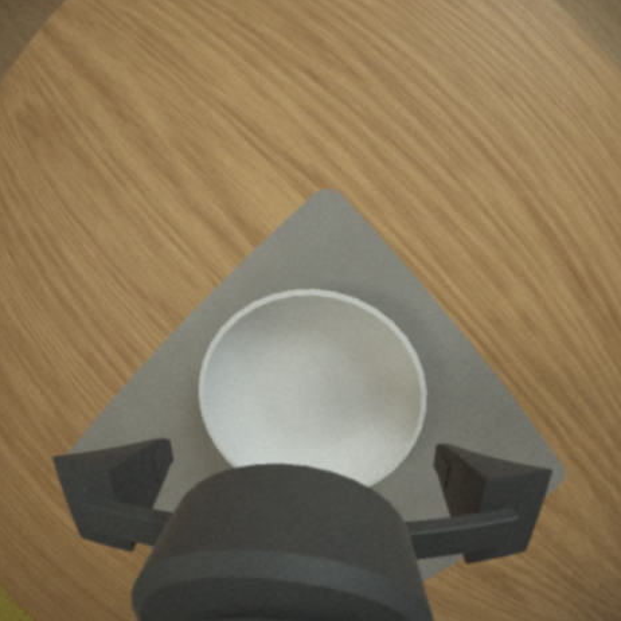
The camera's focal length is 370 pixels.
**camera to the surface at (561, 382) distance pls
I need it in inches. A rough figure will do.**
8

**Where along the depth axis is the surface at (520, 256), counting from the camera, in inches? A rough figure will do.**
8

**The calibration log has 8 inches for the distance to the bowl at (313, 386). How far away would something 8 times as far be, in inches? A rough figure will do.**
64

